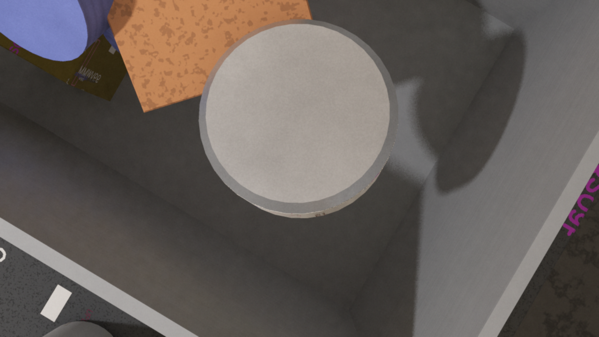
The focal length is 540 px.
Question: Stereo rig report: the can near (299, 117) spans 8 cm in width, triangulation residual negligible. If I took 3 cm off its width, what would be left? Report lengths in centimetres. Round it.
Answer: 5 cm.

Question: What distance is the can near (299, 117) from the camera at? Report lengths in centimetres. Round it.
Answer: 21 cm.

